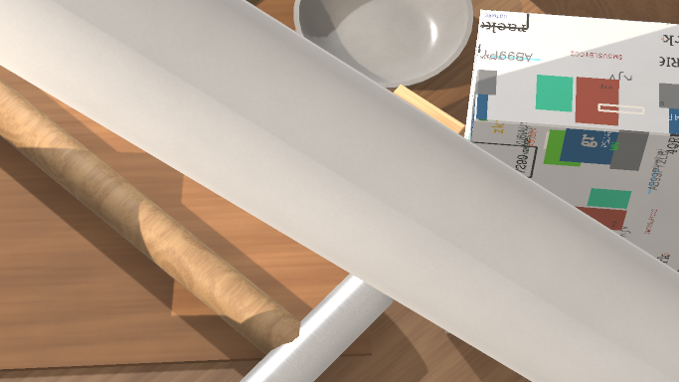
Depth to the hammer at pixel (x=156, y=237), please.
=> Around 0.996 m.
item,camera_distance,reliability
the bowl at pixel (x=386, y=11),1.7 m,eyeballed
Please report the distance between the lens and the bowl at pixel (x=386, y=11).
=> Around 1.099 m.
